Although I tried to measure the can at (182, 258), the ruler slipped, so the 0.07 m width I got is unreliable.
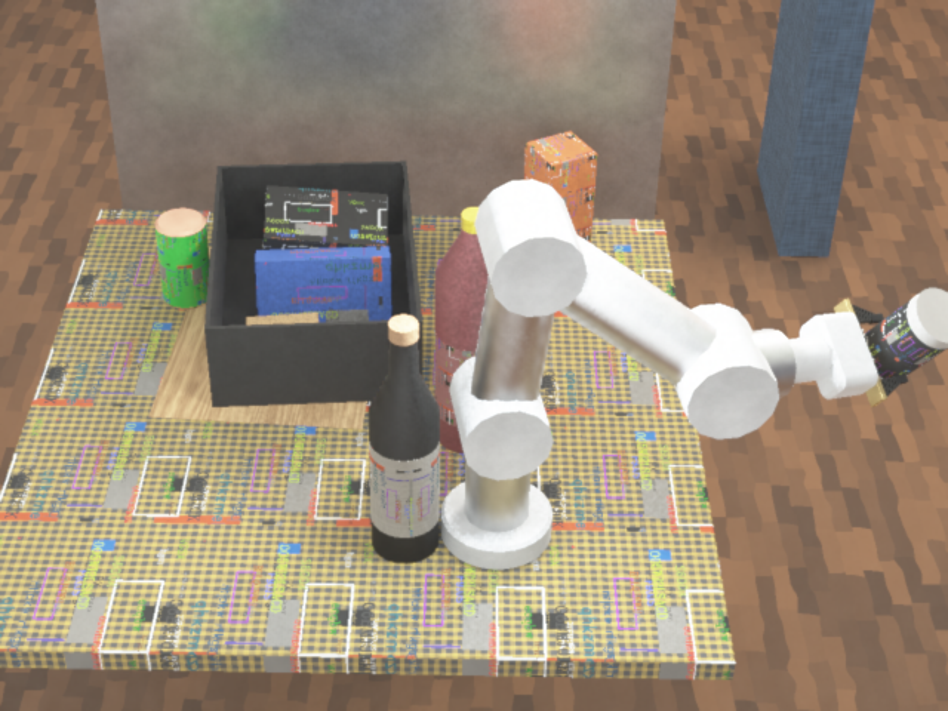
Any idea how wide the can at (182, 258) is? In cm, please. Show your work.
Depth ≈ 214.0 cm
Opposite edges: (158, 261), (208, 256)
Size in the image = √((208 - 158)² + (261 - 256)²) = 50 px
Focal length ≈ 1630 px
True size = depth · size in the image / focal length = 214.0 · 50 / 1630 = 6.6 cm
